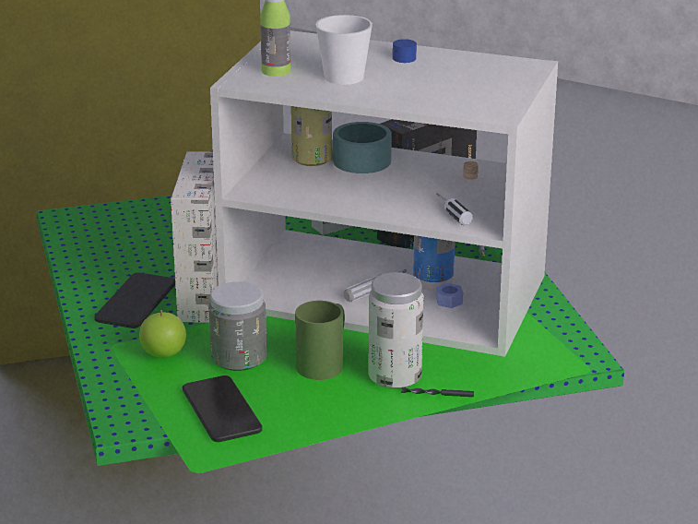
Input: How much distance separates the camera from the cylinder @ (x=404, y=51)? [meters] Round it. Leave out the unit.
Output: 2.5
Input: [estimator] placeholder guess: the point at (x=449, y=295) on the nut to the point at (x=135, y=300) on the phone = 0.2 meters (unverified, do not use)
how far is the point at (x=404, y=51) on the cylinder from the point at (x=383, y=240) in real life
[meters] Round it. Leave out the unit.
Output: 0.4
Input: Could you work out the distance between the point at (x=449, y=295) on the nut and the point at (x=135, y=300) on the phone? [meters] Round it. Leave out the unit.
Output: 0.5
